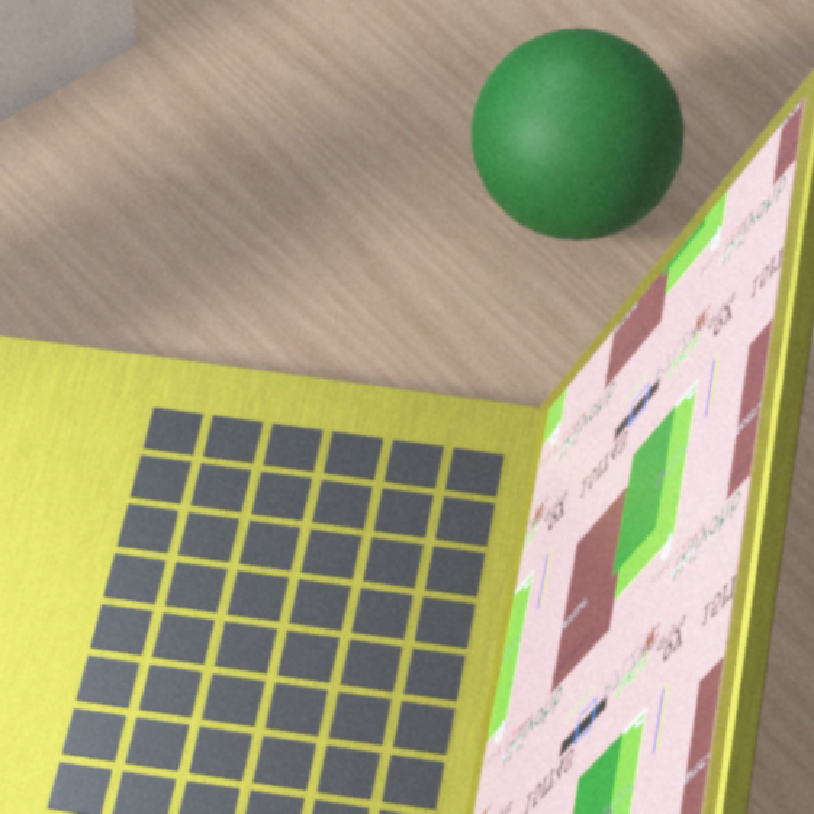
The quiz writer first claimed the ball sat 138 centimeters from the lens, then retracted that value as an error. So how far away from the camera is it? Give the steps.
Real span ~ 6.7 cm
Edges: (472, 134), (684, 134)
Span in the image = 684 - 472 = 212 px
Focal length ~ 4080 px
Depth = focal length * real span / span in the image = 4080 * 6.7 / 212 = 128.9 cm
